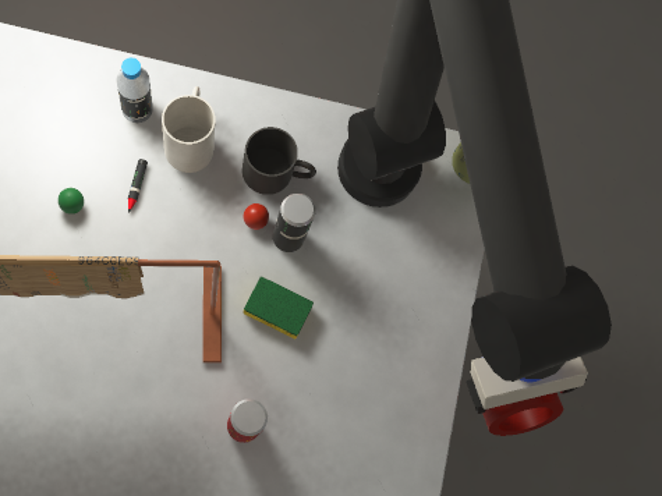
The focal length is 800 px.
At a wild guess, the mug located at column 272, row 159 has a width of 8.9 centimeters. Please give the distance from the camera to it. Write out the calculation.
True span ≈ 10.2 cm
Opposite edges: (245, 182), (296, 145)
Span in the image = sqrt((296 - 245)^2 + (182 - 145)^2) = 63 px
Depth = focal length * true span / span in the image = 800 * 10.2 / 63 = 129.5 cm
